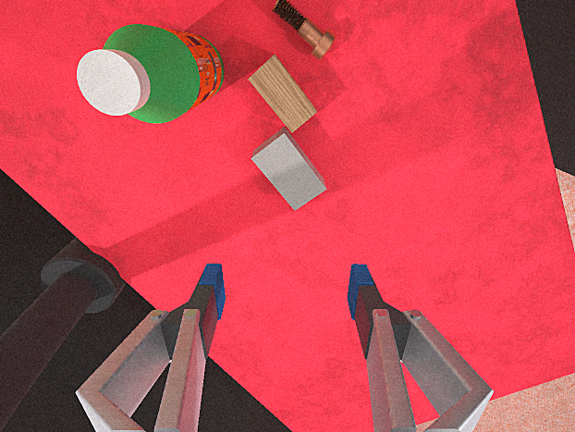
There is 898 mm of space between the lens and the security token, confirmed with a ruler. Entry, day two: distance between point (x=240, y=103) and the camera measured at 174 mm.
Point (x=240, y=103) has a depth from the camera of 174 mm.
